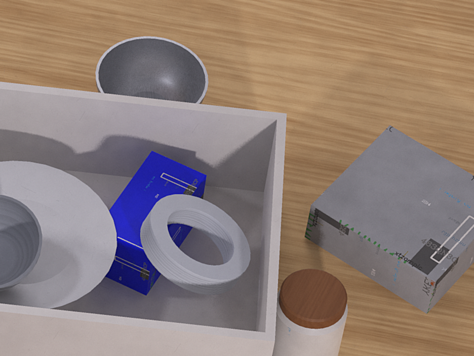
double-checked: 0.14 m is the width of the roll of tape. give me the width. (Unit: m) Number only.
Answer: 0.14
